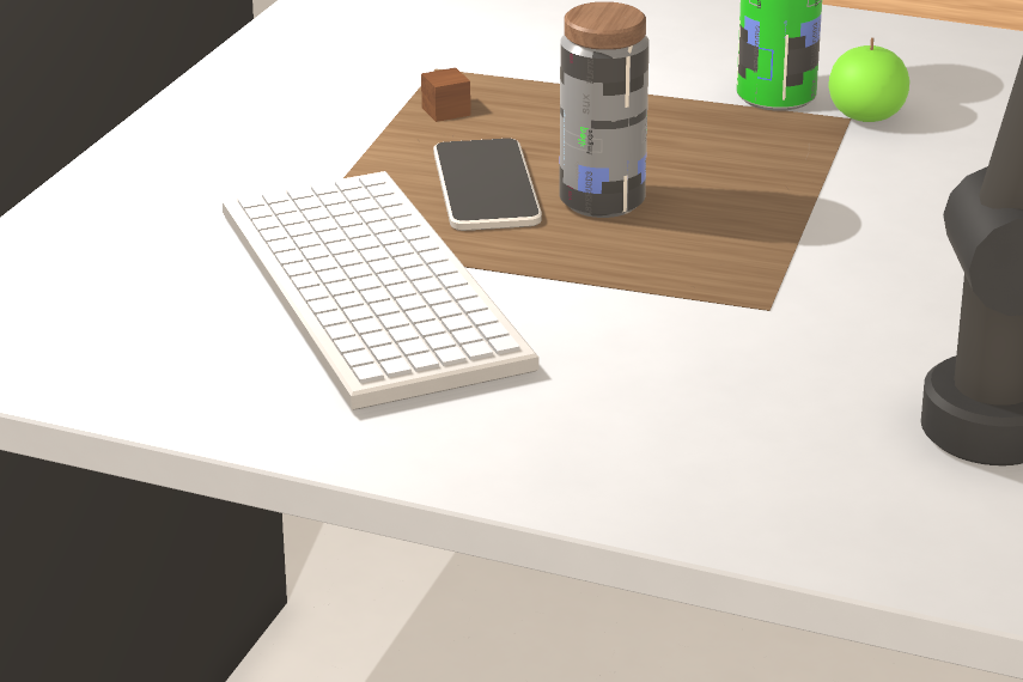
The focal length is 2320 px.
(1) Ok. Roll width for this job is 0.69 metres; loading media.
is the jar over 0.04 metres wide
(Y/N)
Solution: Y
